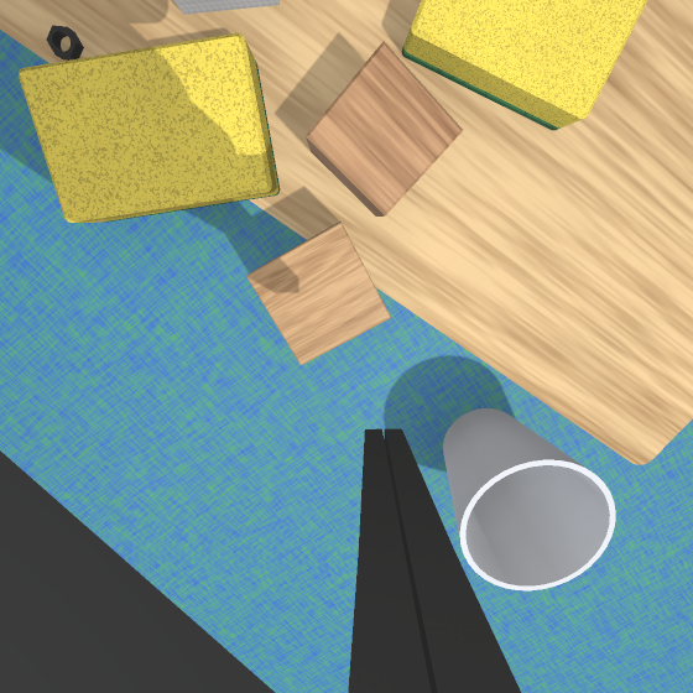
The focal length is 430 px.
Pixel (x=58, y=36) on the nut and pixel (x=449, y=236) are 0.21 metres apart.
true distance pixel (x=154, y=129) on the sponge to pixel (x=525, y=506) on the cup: 0.269 metres
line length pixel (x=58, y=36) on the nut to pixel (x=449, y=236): 0.21 metres
